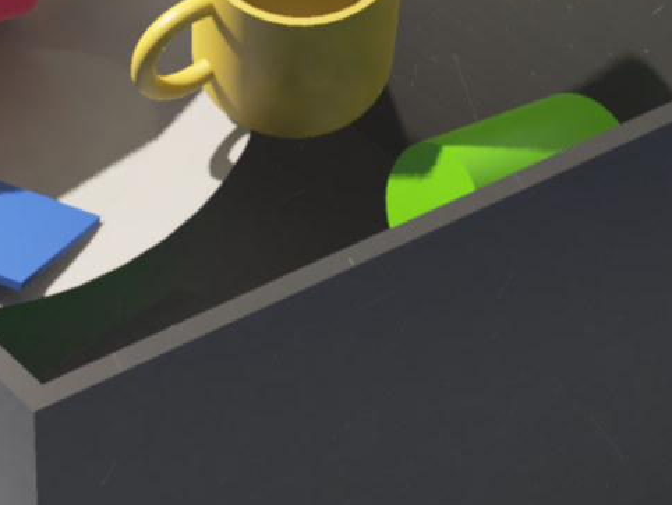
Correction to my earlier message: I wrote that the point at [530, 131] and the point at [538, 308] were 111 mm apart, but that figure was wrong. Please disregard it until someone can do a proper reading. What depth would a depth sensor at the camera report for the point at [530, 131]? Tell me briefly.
Looks like 1267 mm.
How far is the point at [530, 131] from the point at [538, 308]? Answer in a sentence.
My estimate is 120 mm.
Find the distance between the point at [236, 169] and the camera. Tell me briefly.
Around 1503 mm.
